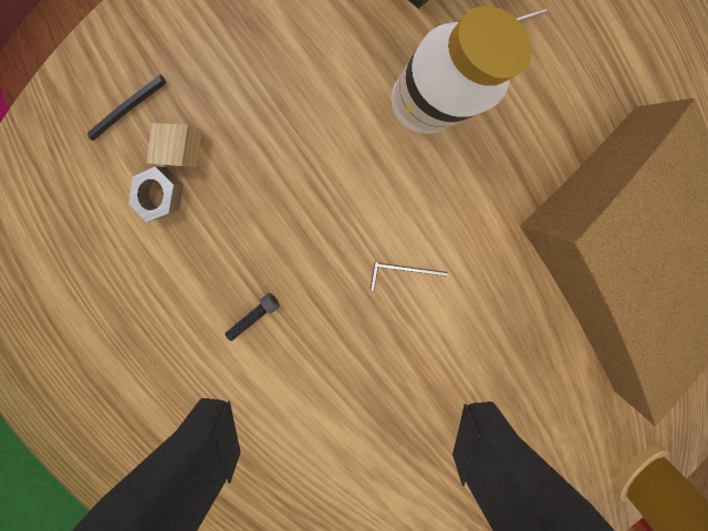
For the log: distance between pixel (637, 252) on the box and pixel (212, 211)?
27.7 cm
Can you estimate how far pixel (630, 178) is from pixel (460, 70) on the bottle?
13.6 cm
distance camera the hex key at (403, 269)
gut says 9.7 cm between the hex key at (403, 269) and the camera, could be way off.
24 cm
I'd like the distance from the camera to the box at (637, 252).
17.7 cm
